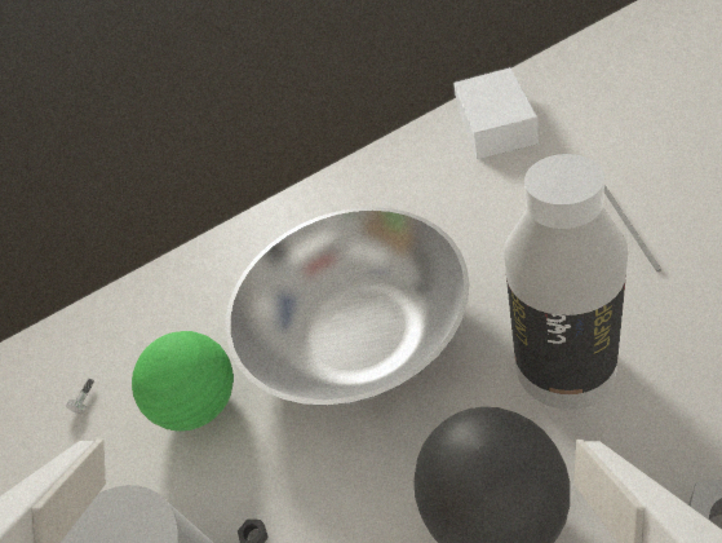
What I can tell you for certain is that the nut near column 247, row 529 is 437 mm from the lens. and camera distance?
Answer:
437 mm
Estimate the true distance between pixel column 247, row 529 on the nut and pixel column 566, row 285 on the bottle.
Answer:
Approx. 271 mm
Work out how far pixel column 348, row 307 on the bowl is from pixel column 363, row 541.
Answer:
Approx. 197 mm
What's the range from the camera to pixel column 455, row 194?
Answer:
Approx. 621 mm
